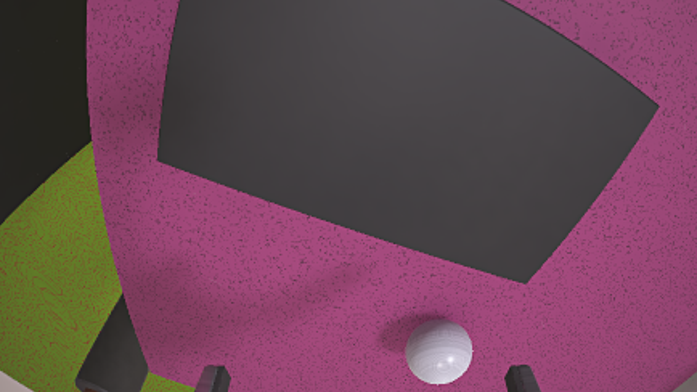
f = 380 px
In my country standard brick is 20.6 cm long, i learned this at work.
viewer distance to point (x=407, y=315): 23.5 cm
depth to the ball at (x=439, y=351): 20.2 cm
